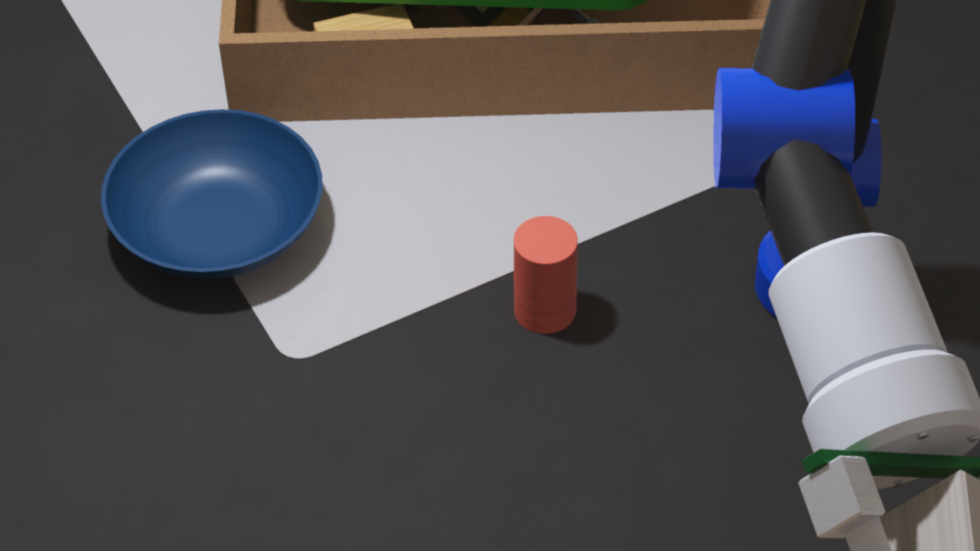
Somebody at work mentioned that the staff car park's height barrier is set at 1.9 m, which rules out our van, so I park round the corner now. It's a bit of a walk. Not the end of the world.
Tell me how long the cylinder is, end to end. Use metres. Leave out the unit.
0.08
